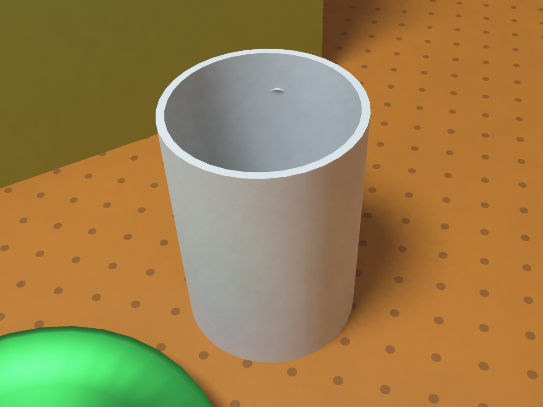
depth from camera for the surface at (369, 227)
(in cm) 33.3
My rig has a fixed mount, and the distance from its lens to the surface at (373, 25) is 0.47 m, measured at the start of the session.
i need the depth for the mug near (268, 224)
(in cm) 21.9
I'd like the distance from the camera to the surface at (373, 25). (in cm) 47
